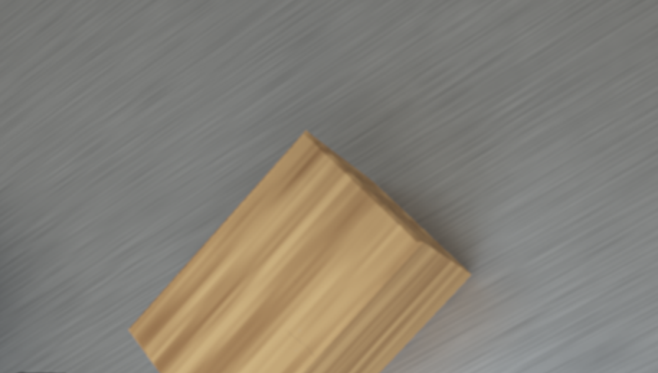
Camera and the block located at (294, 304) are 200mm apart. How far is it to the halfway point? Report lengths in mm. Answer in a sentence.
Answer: That comes to 100mm.
